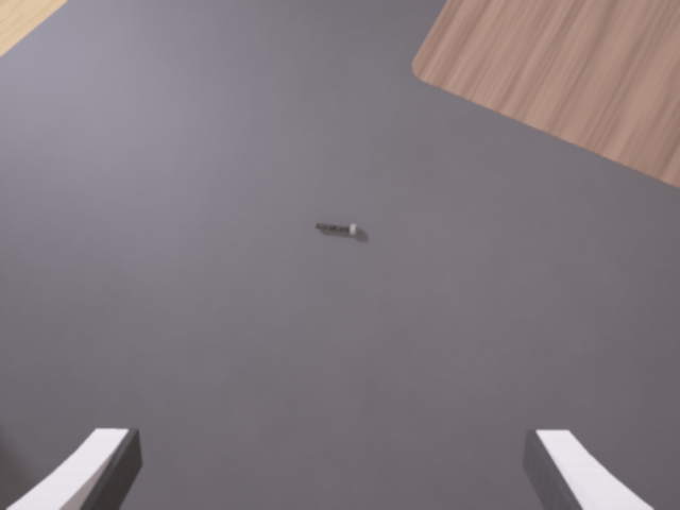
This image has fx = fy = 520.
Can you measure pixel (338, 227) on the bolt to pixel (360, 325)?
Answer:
Roughly 0.05 m
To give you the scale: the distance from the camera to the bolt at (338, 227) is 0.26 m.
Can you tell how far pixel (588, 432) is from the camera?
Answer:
Roughly 0.224 m
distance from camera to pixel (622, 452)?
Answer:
Roughly 0.22 m
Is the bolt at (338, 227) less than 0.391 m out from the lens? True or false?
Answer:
True
